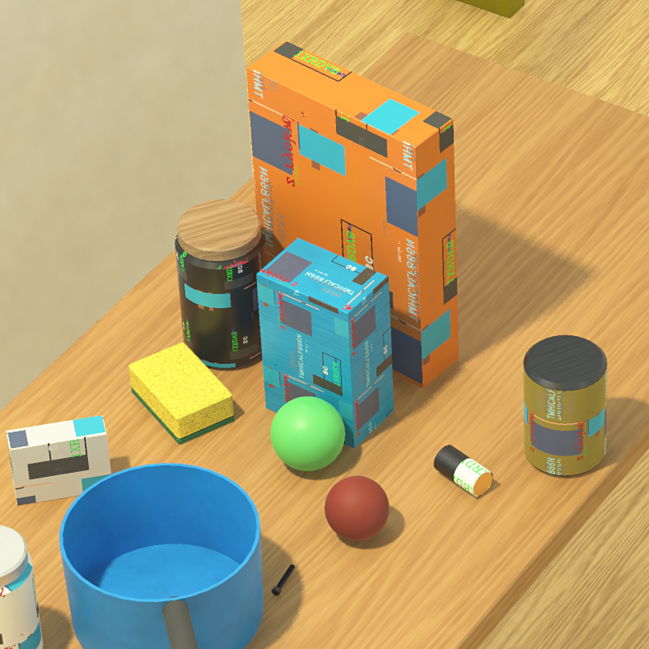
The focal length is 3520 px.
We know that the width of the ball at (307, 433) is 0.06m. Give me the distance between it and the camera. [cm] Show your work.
True size ≈ 6.0 cm (given)
Edges: (281, 459), (334, 407)
Apparent size = √((334 - 281)² + (459 - 407)²) = 74 px
Distance from the camera = focal length · true size / apparent size = 3520 · 6.0 / 74 = 285.4 cm
